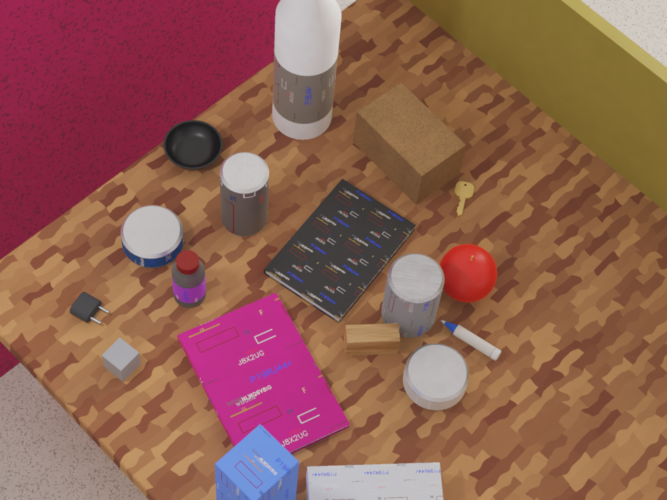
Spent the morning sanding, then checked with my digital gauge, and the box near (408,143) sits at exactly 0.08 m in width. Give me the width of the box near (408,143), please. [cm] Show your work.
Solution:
True size = 8.0 cm (given)
There's nothing to calculate: the width is 8.0 cm.
